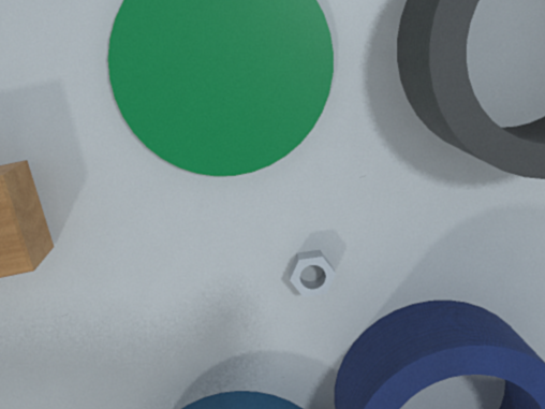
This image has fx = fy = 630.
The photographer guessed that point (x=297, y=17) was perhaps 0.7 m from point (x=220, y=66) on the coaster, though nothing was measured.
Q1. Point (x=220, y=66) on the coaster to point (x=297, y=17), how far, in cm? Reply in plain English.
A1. Taking depth into account, point (x=220, y=66) on the coaster and point (x=297, y=17) are 3.9 centimetres apart.

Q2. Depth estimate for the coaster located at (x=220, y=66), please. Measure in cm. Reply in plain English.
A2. The camera is separated from the coaster located at (x=220, y=66) by 27.6 centimetres.

